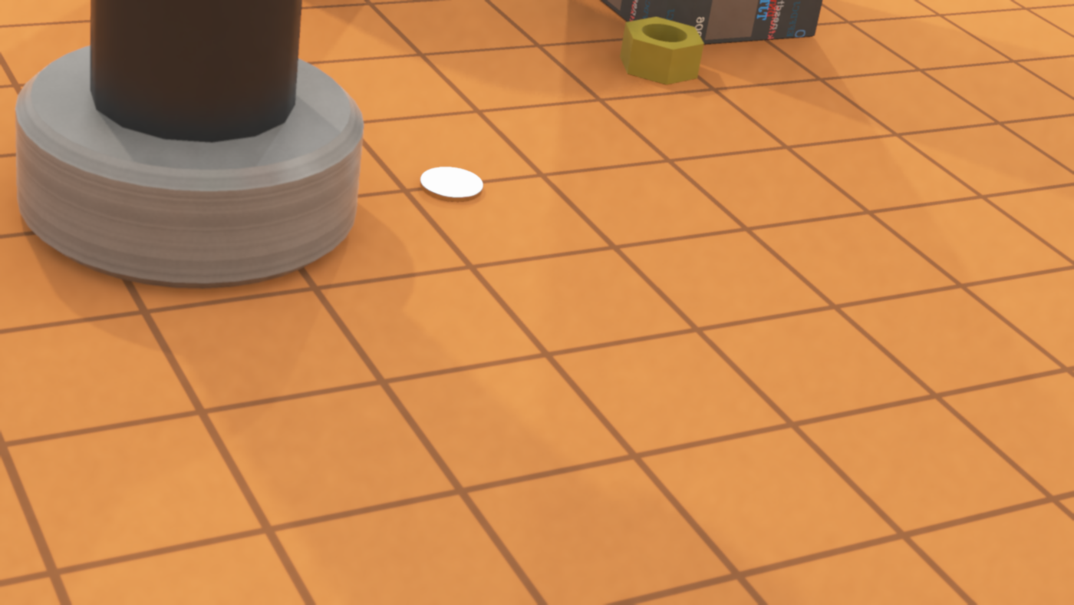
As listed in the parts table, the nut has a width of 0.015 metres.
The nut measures 0.015 metres across.
